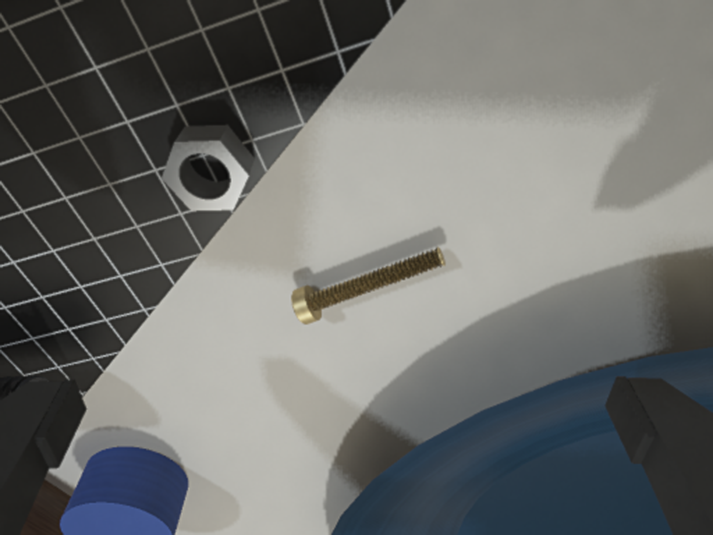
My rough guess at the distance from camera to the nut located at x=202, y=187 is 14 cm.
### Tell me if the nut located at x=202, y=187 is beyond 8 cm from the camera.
yep

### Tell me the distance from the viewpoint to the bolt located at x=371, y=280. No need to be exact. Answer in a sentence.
The bolt located at x=371, y=280 has a depth from the camera of 14 cm.

